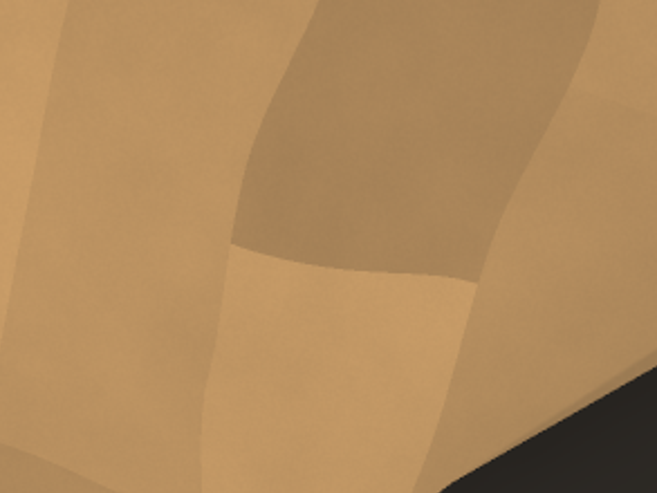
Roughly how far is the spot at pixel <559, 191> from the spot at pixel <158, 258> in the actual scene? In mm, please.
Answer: ~83 millimetres
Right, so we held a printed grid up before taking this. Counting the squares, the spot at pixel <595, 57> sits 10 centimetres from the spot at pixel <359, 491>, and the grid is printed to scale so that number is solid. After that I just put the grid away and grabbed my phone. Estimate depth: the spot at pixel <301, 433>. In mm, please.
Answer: ~211 millimetres
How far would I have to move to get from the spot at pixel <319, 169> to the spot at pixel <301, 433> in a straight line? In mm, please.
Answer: ~56 millimetres
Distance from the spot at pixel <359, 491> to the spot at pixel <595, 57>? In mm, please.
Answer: 100 millimetres
